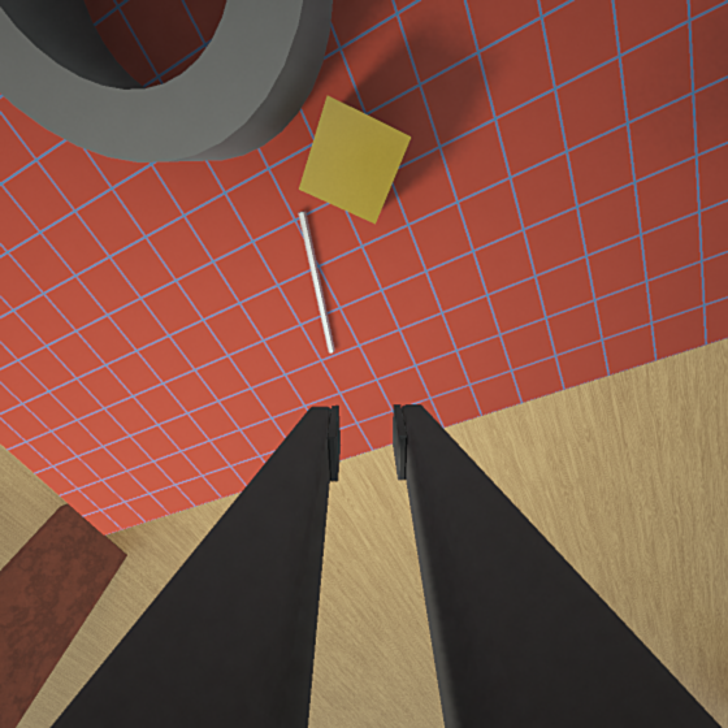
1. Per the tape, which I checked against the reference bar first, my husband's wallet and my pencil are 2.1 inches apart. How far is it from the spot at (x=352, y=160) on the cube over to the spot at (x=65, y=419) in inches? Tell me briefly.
That's roughly 9.6 inches.
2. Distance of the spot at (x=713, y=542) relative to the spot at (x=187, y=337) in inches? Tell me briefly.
Straight line: 76 inches.
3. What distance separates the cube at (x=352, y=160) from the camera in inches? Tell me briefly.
Approximately 5.4 inches.
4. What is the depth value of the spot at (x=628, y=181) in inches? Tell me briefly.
Close to 6.5 inches.
